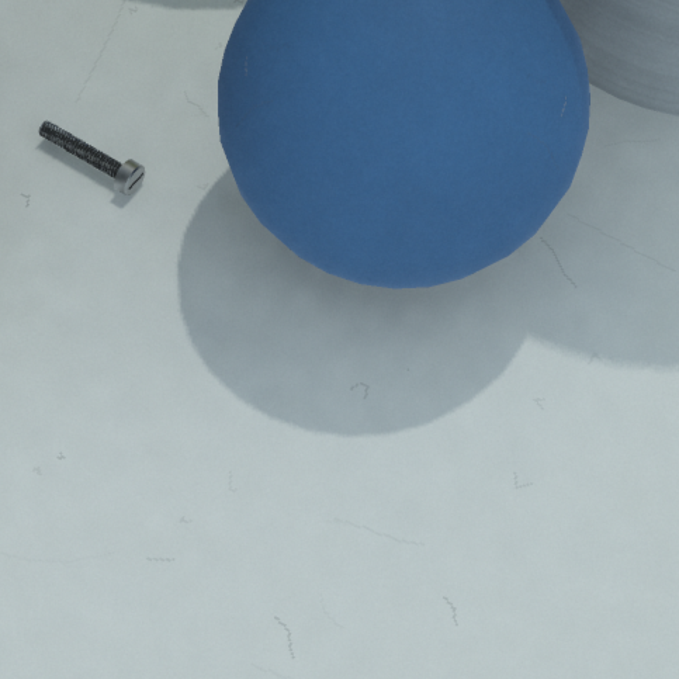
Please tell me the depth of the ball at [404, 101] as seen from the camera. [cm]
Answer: I'd estimate 26.1 centimetres.
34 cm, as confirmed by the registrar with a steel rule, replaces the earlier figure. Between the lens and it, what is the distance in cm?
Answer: It's 34 centimetres, as stated.
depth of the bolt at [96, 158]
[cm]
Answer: That's 40.5 centimetres.
